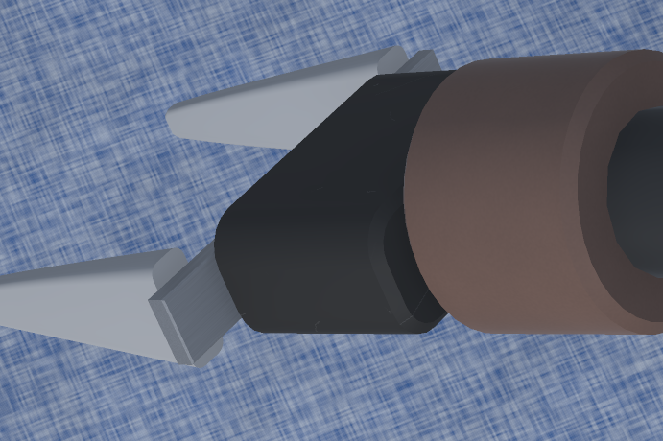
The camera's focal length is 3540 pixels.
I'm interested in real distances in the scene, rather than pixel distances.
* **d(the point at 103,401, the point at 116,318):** 380 mm
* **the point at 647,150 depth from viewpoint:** 841 mm
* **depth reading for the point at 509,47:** 1359 mm
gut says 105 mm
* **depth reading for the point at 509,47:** 1359 mm
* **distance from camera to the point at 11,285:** 950 mm
